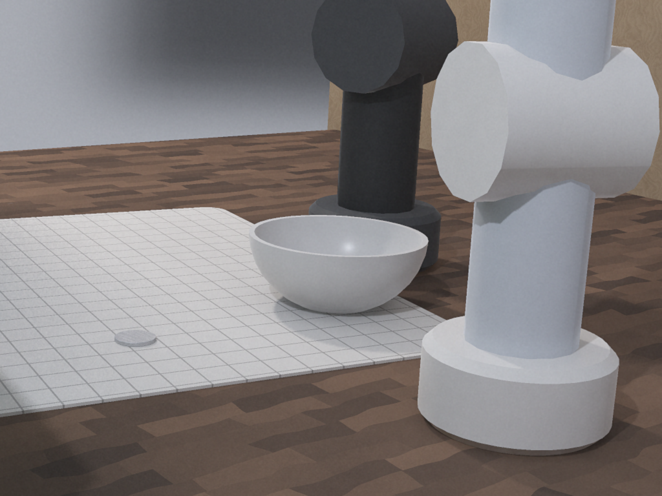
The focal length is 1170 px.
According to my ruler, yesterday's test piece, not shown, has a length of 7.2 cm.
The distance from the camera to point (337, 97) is 129.1 cm.
